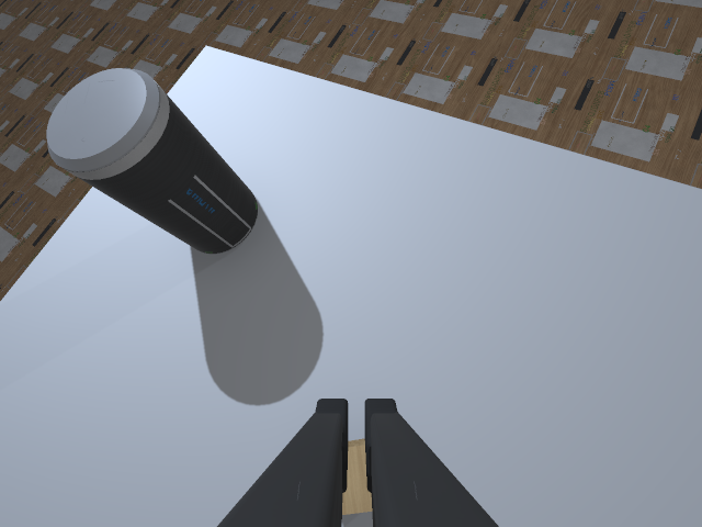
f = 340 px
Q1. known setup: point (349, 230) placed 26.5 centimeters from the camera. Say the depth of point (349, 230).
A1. 26.5 centimeters

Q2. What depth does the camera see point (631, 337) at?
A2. 20.4 centimeters

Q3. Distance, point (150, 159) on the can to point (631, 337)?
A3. 29.1 centimeters

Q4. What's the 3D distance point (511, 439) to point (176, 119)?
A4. 26.4 centimeters

